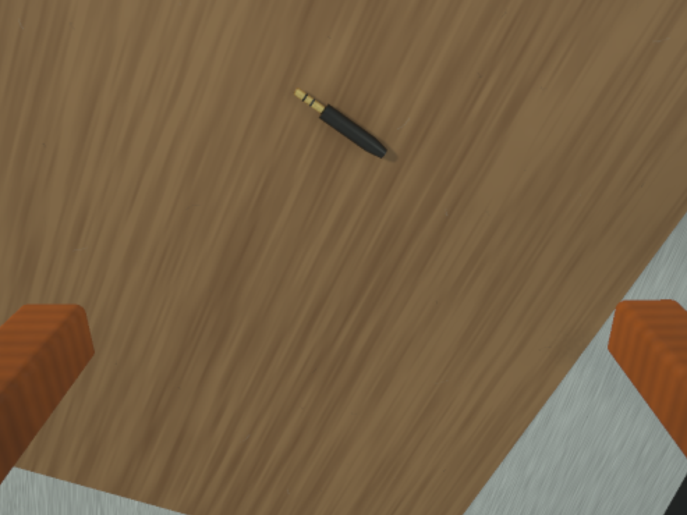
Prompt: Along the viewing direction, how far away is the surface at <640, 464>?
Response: About 12.9 inches

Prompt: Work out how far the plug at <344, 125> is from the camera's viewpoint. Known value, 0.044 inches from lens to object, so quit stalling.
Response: Roughly 9 inches. The 0.044 inches figure must have the wrong number or unit.

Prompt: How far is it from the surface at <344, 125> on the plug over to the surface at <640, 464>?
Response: About 10.5 inches

